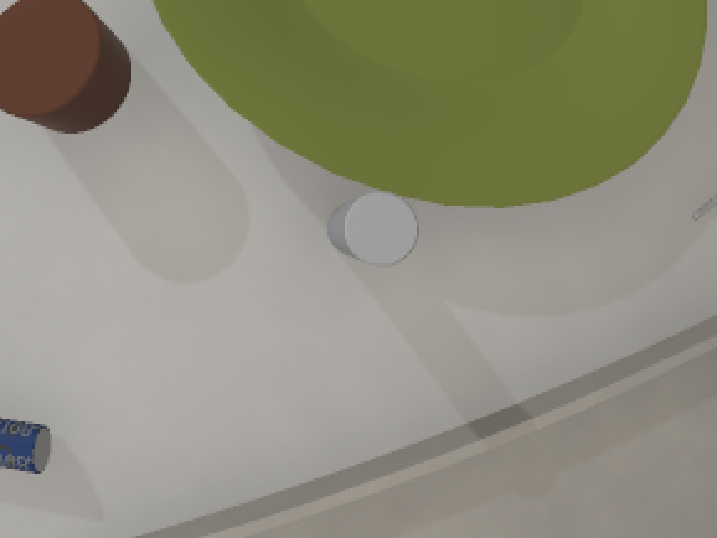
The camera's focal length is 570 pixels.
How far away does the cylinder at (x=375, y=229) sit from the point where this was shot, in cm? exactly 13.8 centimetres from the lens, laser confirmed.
13.8 centimetres
